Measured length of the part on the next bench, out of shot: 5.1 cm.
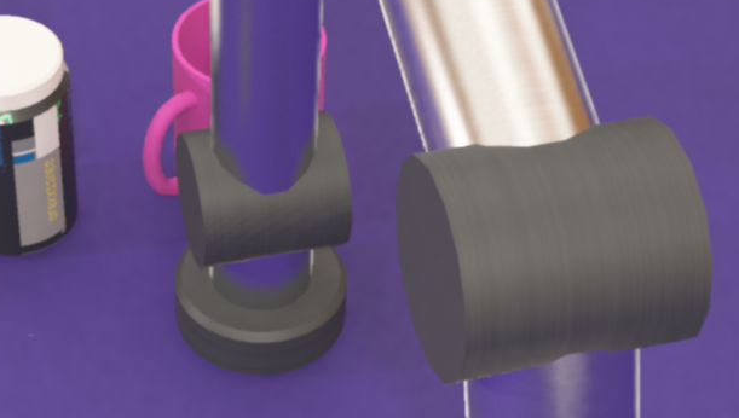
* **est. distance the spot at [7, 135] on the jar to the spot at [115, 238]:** 11.6 cm.
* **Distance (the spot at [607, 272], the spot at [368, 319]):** 58.1 cm.
